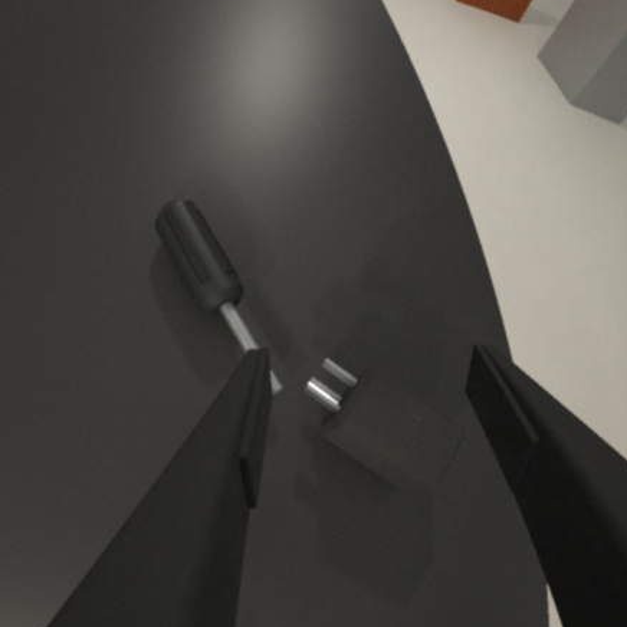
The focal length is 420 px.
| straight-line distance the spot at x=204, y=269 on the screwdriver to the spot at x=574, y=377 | 58 inches |
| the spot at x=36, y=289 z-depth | 7 inches |
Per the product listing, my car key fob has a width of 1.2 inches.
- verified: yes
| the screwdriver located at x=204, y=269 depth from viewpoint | 7 inches |
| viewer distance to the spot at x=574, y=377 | 50 inches |
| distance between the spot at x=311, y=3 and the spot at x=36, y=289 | 13 inches |
